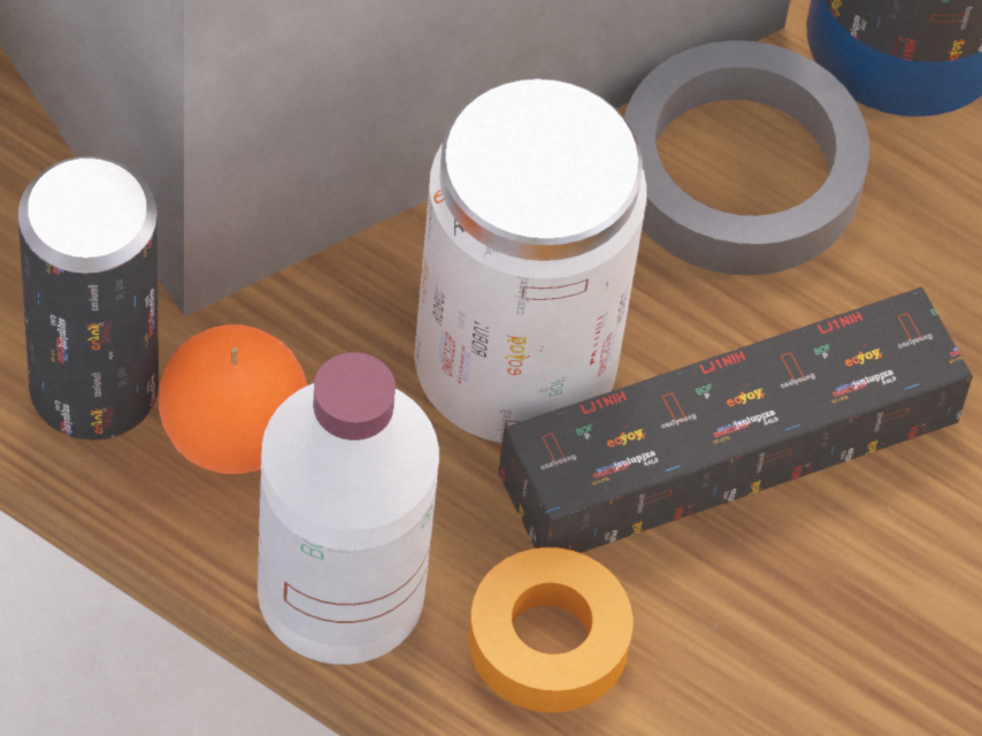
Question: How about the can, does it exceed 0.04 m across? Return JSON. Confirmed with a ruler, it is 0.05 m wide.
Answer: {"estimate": true}

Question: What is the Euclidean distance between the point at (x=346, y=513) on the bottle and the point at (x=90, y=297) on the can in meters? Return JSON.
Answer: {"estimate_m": 0.13}

